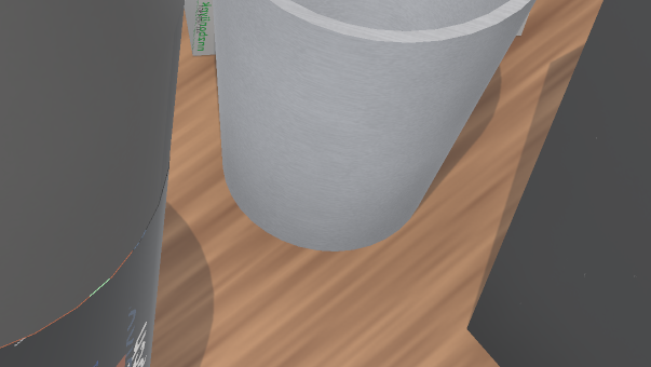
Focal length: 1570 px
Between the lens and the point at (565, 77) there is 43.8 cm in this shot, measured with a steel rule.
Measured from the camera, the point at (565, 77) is 43.8 cm away.
